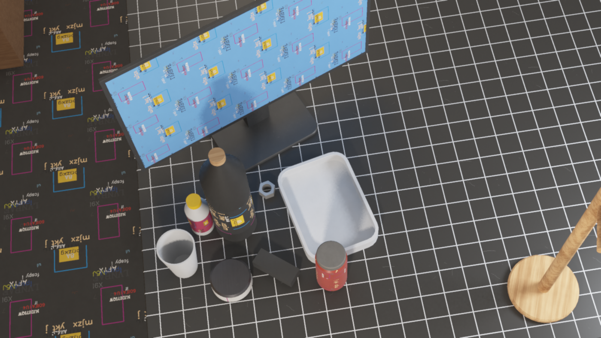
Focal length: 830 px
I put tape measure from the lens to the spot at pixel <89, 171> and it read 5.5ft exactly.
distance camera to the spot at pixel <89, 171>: 5.5ft
